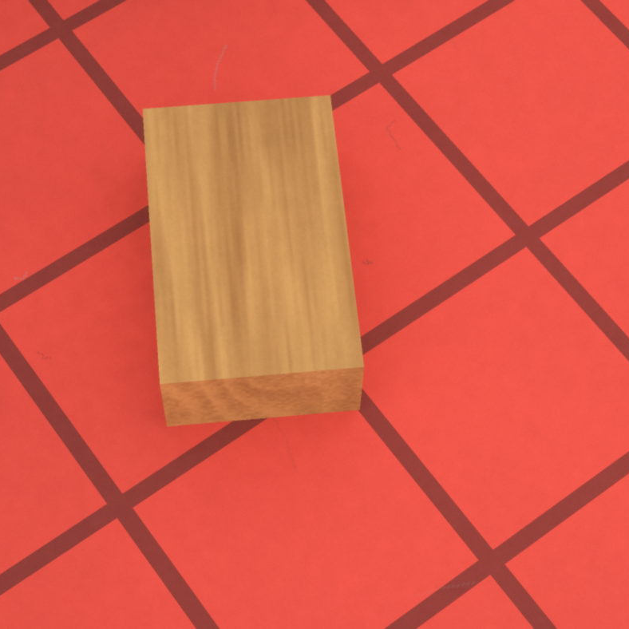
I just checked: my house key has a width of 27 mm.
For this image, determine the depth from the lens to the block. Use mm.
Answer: I'd estimate 312 mm.
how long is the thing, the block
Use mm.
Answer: Estimated 64 mm.
